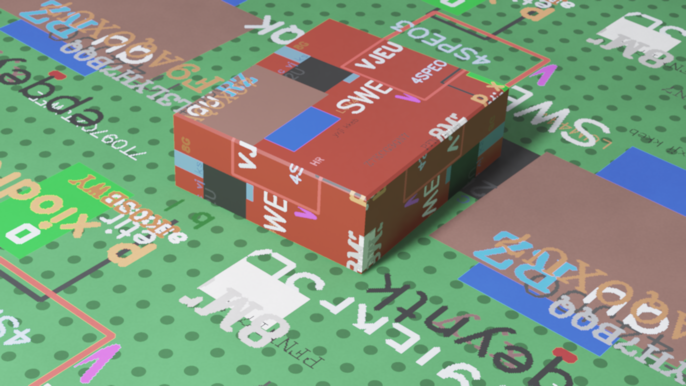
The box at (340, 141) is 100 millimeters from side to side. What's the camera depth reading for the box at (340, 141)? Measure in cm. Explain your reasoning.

Actual span = 10.0 cm (as stated)
Edge pixels: (227, 81), (457, 191)
Apparent span = √((457 - 227)² + (191 - 81)²) = 255 px
Focal length ≈ 1380 px
Depth = focal length · actual span / apparent span = 1380 · 10.0 / 255 = 54.1 cm
